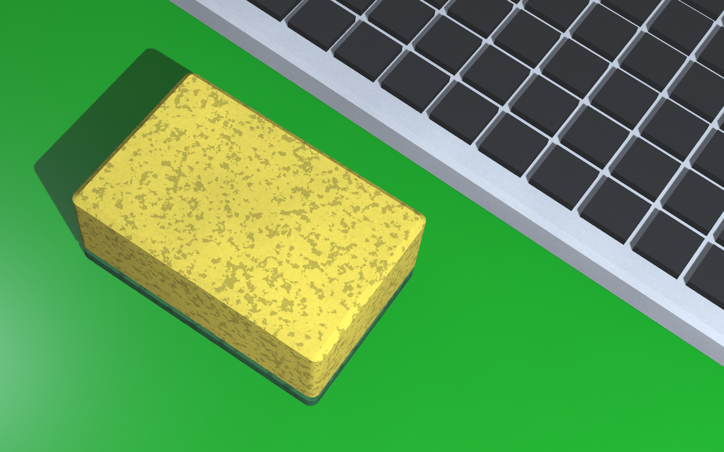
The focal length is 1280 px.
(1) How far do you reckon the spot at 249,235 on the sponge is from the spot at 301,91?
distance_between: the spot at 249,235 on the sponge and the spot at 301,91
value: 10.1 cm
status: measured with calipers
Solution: 10.1 cm
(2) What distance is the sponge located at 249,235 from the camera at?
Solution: around 42.7 cm
